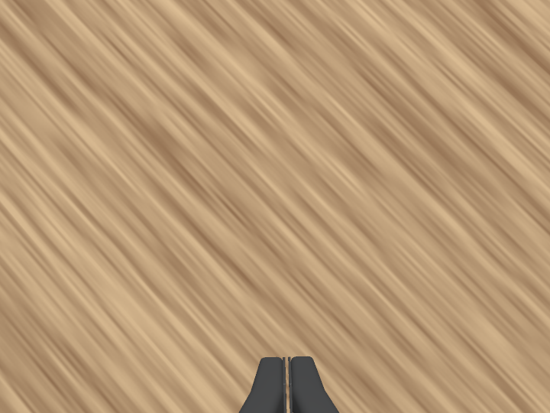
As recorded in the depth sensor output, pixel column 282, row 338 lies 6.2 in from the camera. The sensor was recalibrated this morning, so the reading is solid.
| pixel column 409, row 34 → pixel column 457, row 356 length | 4.7 in. |
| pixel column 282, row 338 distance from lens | 6.2 in. |
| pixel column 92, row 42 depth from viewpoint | 6.8 in. |
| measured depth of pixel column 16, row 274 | 6.4 in. |
